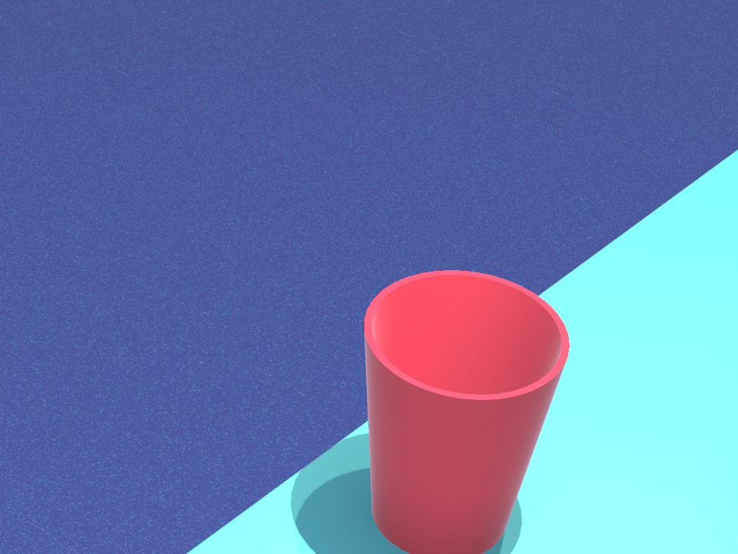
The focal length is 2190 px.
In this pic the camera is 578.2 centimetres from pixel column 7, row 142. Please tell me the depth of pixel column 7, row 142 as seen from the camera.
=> Based on your figure, 578.2 centimetres.
